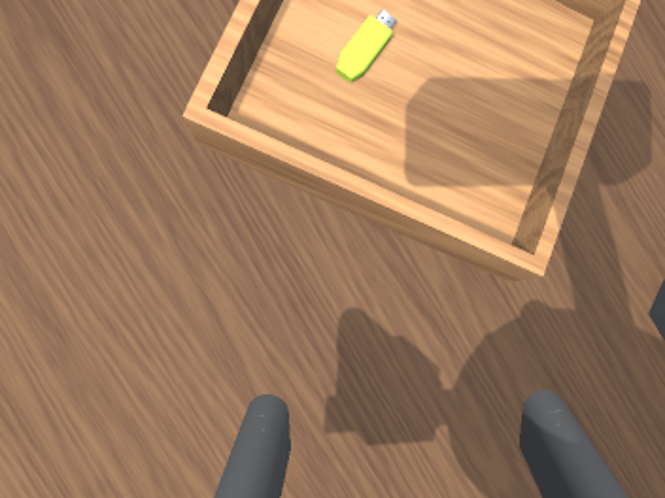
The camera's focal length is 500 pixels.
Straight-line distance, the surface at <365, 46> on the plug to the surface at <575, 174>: 10 centimeters.
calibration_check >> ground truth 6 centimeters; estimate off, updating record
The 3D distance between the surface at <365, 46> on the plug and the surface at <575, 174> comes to 6 centimeters.
